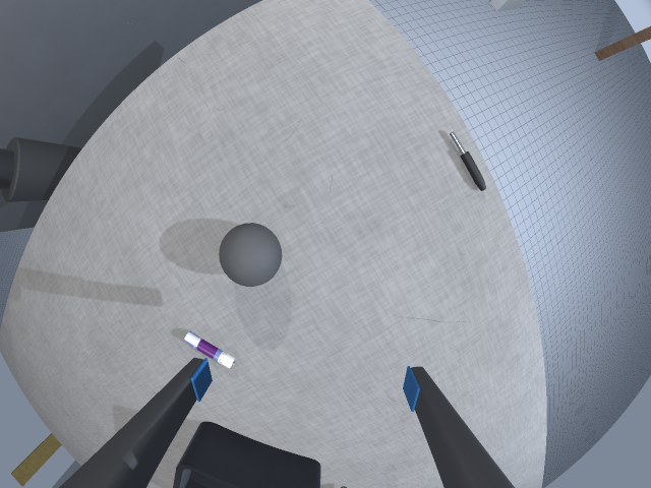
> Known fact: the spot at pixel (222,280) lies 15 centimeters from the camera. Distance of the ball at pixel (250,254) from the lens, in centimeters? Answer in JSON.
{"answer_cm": 11.5}
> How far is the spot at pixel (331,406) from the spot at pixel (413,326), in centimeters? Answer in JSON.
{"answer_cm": 8.4}
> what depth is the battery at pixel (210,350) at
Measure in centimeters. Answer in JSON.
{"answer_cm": 14.9}
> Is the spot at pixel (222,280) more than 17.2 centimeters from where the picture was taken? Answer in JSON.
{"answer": false}
